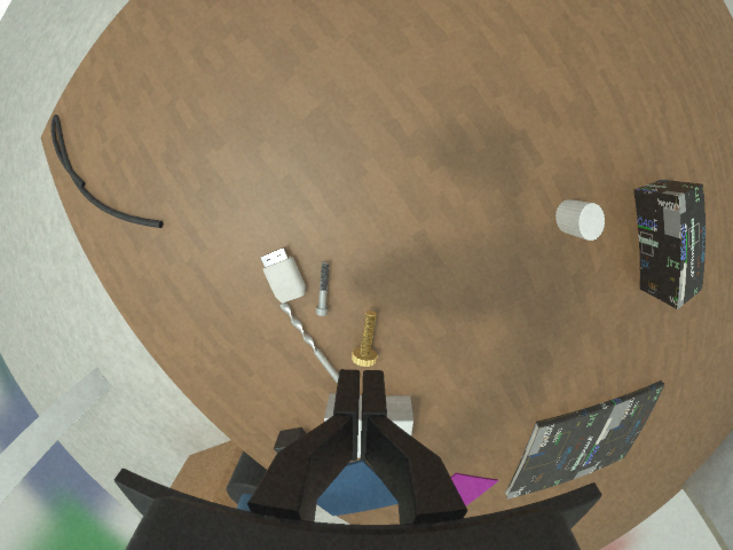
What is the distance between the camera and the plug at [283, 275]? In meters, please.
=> 0.2m
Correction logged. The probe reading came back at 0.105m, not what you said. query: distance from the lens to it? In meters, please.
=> 0.105m
